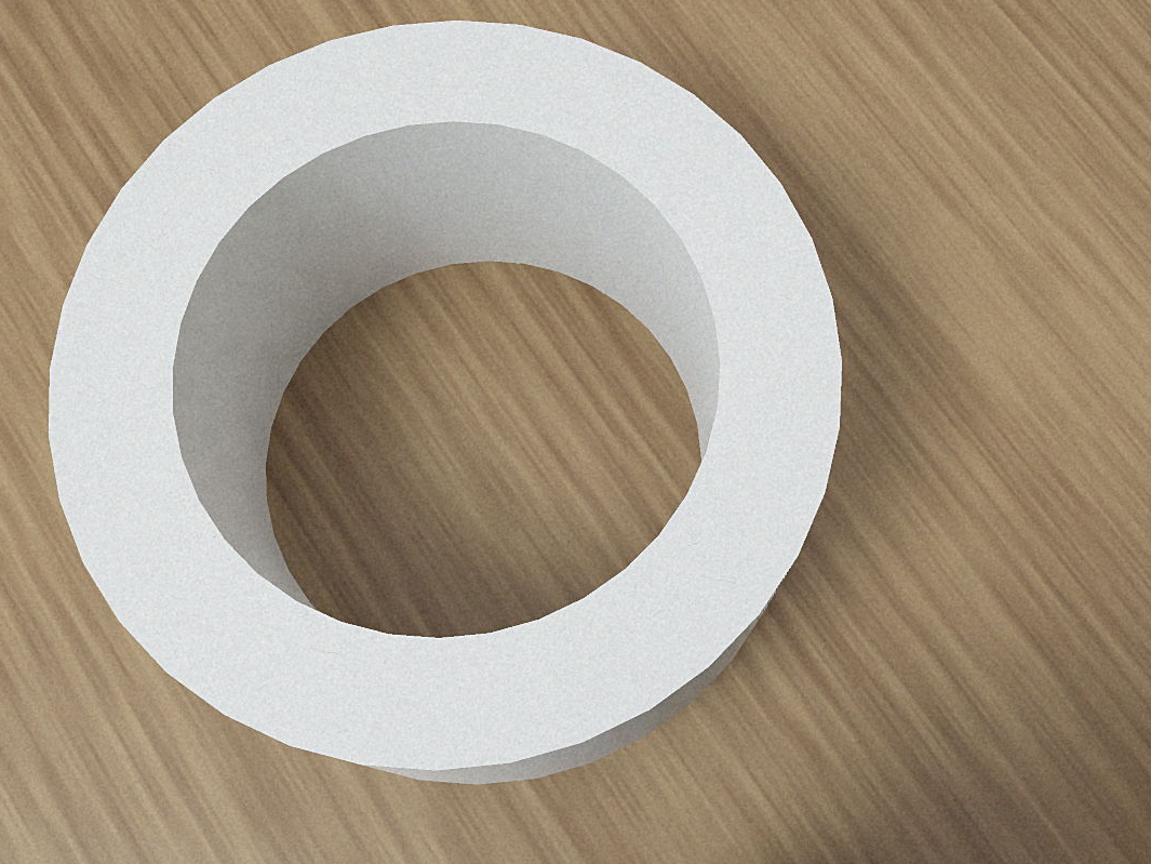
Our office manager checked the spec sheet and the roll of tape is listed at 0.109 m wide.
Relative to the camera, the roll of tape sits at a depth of 0.209 m.
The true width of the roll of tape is 0.109 m.
